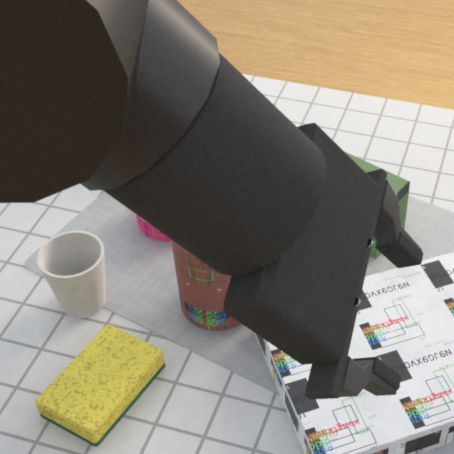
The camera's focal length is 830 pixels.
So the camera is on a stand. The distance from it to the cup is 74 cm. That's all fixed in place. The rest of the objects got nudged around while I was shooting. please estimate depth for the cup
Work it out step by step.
Depth: about 74.0 cm (given)
There's nothing to calculate: the depth is 74.0 cm.
